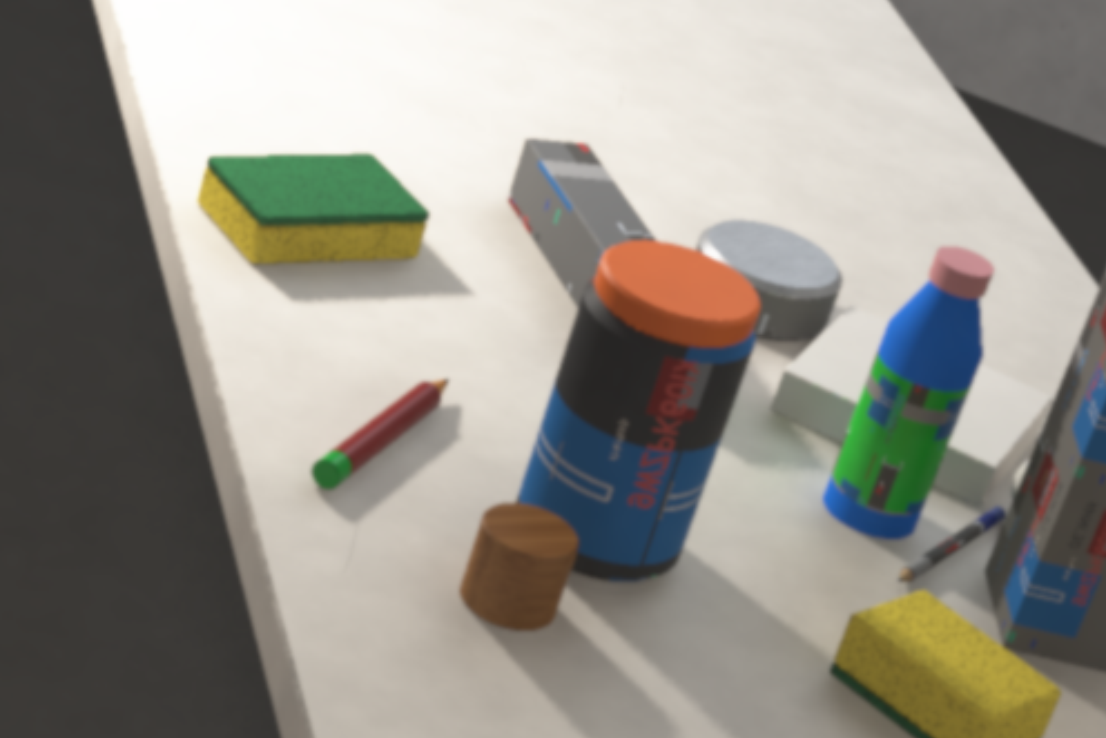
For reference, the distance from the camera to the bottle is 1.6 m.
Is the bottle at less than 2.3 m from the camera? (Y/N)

Y

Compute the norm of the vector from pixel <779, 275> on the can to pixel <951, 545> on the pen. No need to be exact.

0.2 m

